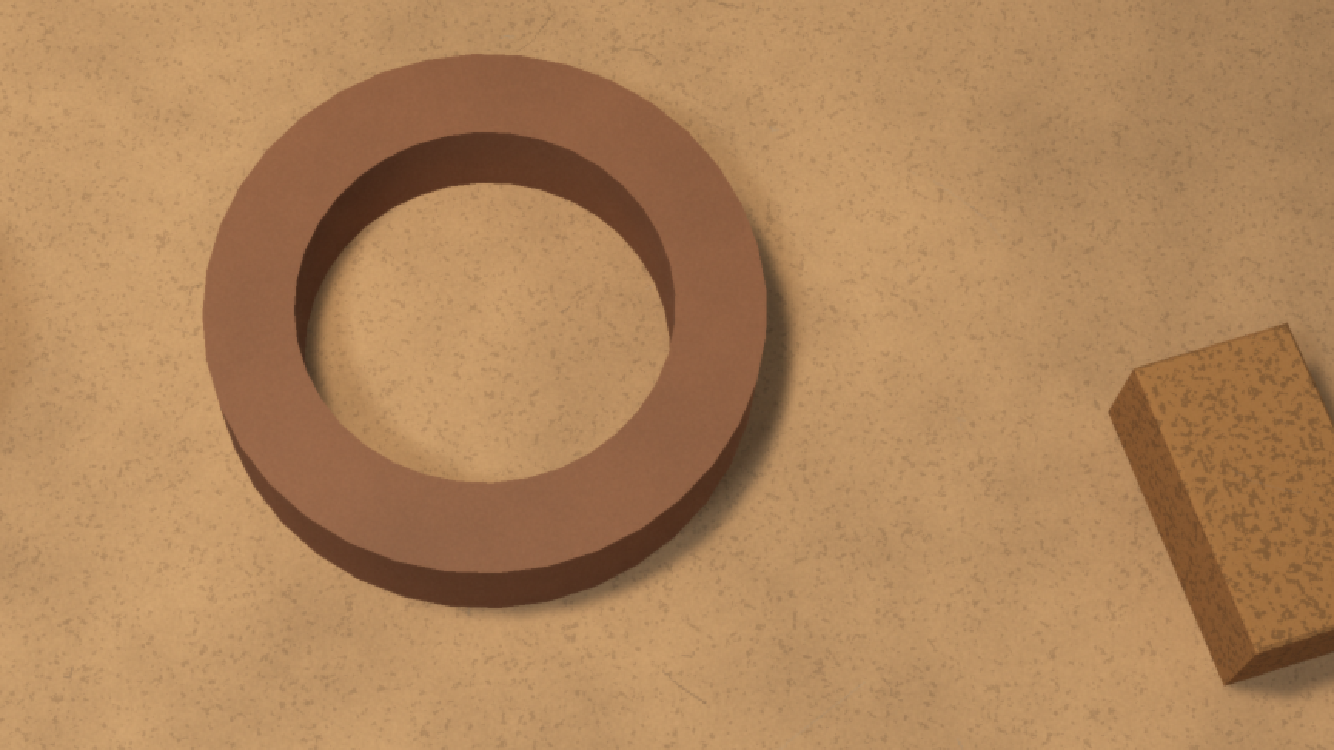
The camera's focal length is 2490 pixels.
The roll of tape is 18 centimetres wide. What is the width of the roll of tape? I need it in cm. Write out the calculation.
True size ≈ 18.0 cm (as stated)
So the width is 18.0 cm.
